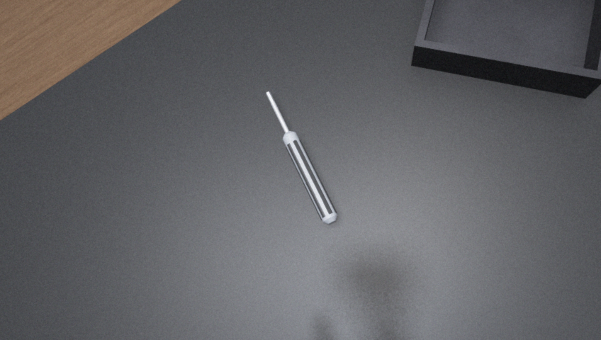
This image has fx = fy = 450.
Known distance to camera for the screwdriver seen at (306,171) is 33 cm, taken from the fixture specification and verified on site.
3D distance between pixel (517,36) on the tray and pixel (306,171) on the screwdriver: 19 cm
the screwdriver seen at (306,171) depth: 33 cm
